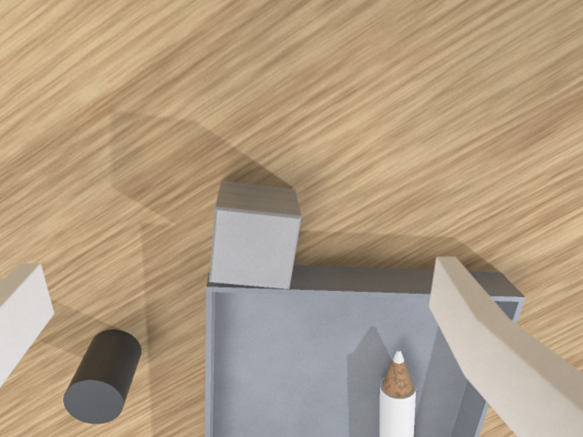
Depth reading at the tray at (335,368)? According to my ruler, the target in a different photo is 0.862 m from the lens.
About 0.248 m.
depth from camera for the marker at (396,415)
About 0.24 m.
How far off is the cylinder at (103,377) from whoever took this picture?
About 0.202 m.
